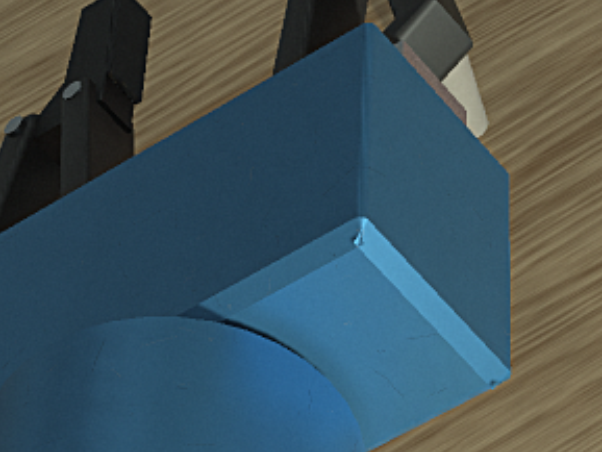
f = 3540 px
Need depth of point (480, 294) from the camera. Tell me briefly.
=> Roughly 60 cm.
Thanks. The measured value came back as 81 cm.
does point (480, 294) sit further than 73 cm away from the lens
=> yes
